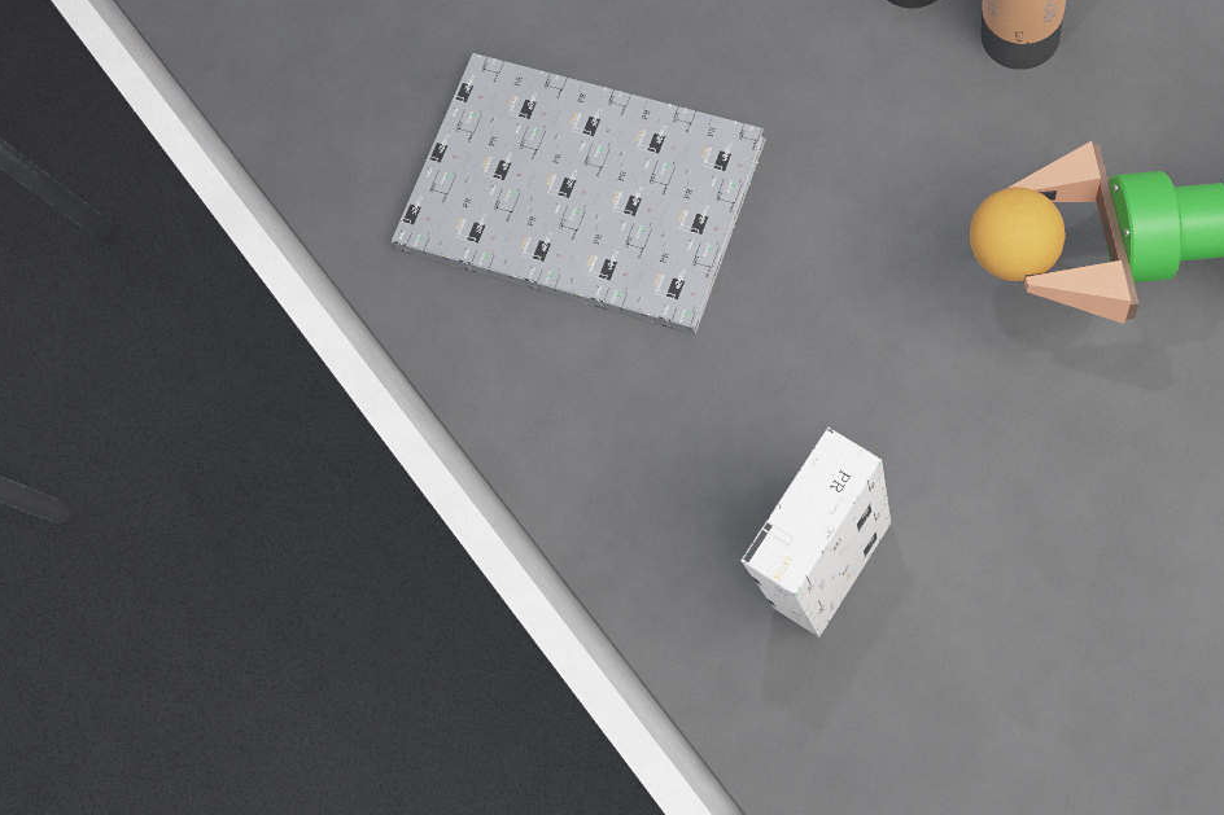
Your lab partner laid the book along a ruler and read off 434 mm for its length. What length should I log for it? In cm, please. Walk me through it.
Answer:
True size ≈ 43.4 cm (from the question)
No estimate is needed, so the answer is 43.4 cm.
